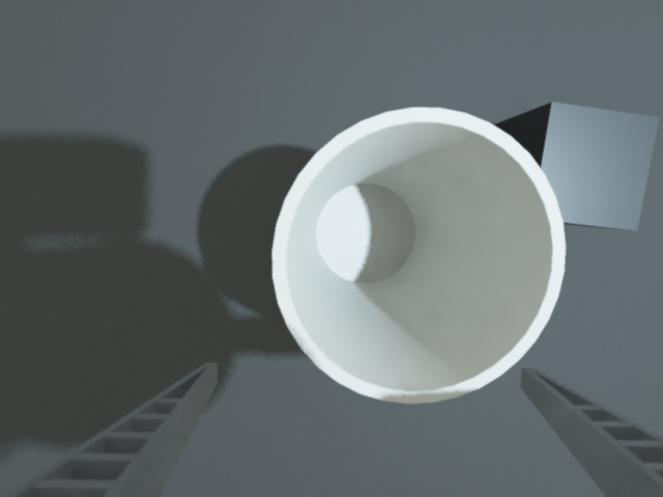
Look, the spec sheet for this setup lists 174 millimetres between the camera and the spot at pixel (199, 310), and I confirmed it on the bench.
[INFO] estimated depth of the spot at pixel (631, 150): 141 millimetres.
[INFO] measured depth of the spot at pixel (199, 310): 174 millimetres.
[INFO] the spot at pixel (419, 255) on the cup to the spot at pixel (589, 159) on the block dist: 68 millimetres.
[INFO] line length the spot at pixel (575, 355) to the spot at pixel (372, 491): 114 millimetres.
